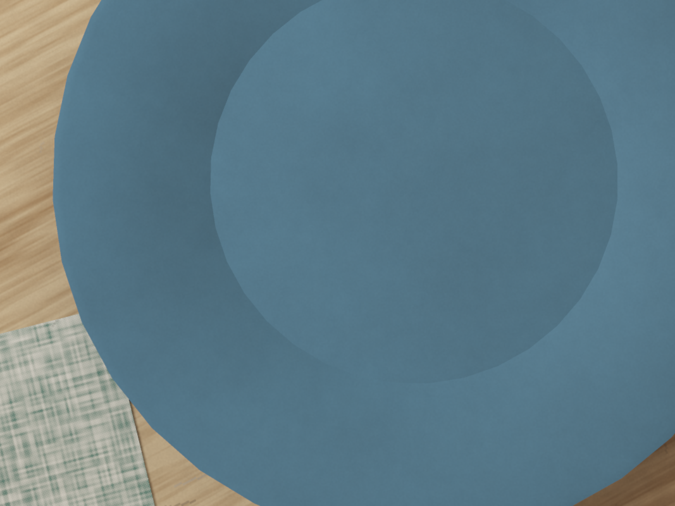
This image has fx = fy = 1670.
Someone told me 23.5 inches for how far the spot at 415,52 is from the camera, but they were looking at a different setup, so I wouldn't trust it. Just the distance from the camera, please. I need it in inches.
22.2
